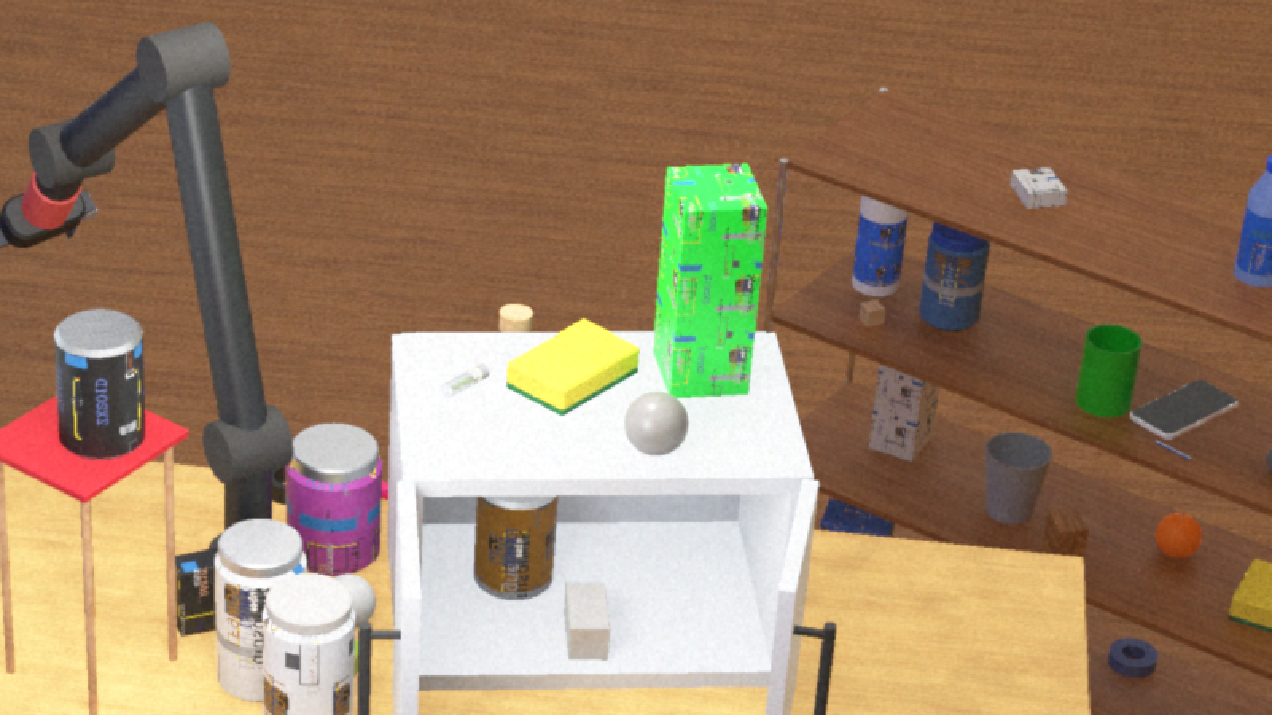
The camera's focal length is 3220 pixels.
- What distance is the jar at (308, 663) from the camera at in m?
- 2.75 metres
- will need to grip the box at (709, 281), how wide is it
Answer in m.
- 0.09 metres
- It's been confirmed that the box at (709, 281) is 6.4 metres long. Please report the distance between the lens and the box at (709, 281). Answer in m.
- 2.81 metres
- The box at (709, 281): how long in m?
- That 6.4 metres doesn't fit this picture. I'd estimate 0.21 metres.
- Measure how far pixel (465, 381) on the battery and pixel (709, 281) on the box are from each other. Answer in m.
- 0.24 metres
